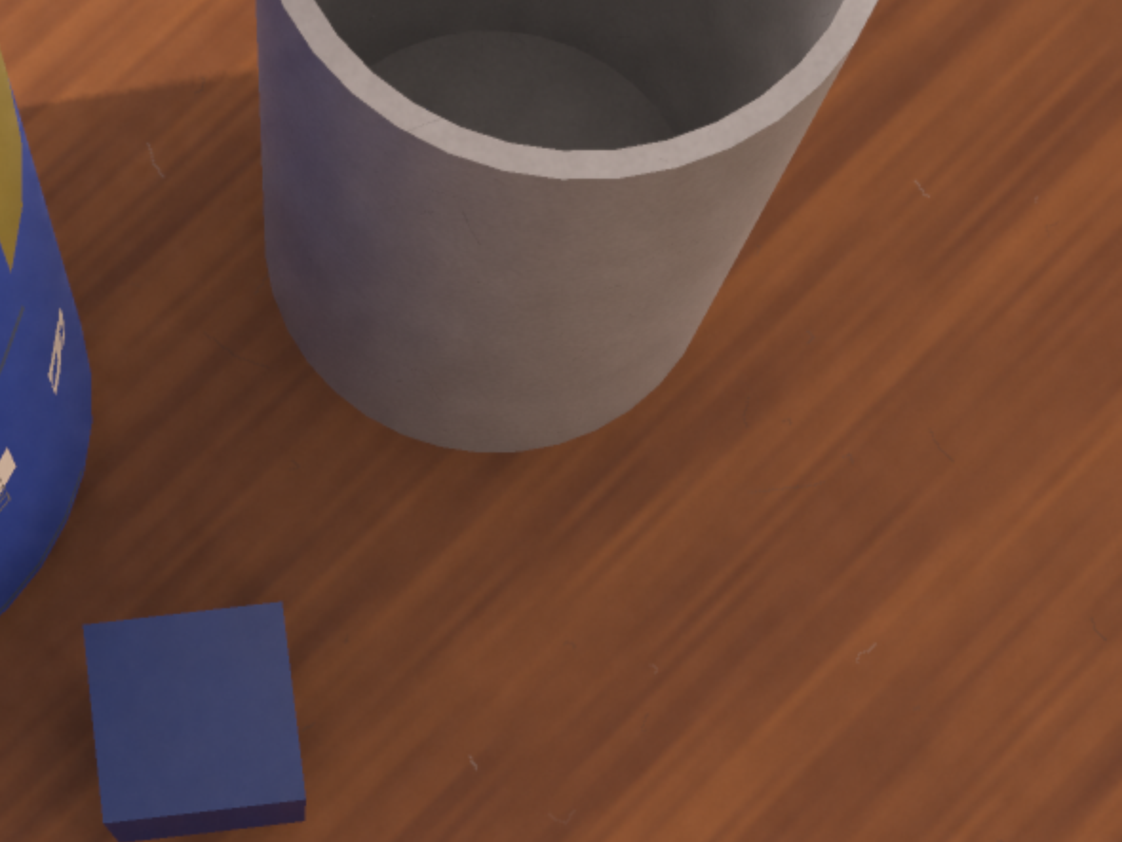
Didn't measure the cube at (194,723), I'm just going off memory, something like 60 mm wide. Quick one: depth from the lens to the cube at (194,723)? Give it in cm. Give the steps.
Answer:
Actual size ~ 2.5 cm
Edges: (94, 734), (293, 711)
Size in the image = sqrt((293 - 94)**2 + (734 - 711)**2) = 200 px
Focal length ~ 2160 px
Distance from the camera = focal length * actual size / size in the image = 2160 * 2.5 / 200 = 27.0 cm
